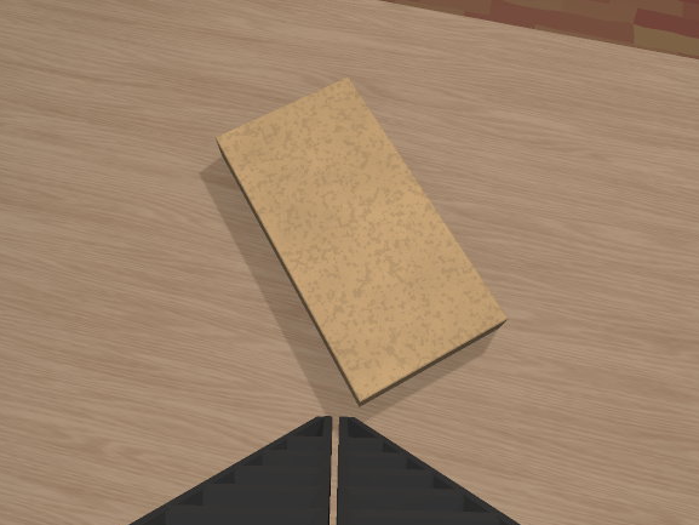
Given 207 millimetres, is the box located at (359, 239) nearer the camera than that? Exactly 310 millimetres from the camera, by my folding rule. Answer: No
